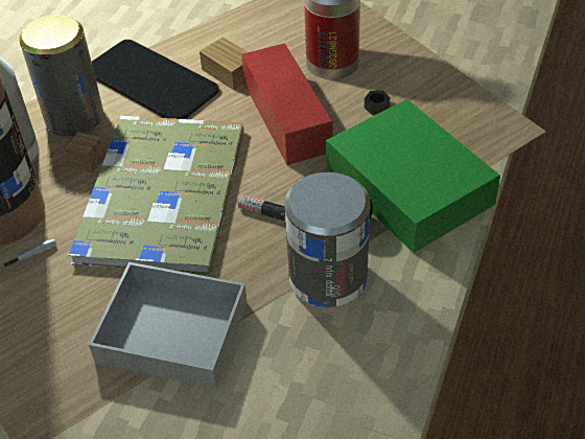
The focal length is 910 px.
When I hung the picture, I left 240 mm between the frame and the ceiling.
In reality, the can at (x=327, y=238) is 71 mm wide.
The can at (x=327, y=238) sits 761 mm from the camera.
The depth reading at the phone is 1058 mm.
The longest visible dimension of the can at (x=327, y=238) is 124 mm.
